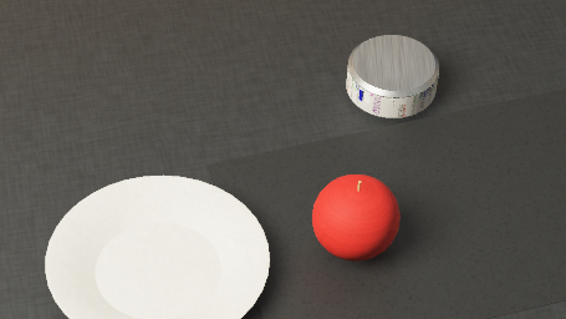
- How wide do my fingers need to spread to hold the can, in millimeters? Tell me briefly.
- I'd estimate 82 mm.
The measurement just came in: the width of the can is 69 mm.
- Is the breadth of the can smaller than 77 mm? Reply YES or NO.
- YES.
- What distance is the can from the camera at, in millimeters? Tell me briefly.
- Depth: 1059 mm.
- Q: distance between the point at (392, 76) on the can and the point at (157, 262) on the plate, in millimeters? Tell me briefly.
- Straight line: 244 mm.
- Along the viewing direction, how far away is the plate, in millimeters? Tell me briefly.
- It's 985 mm away.
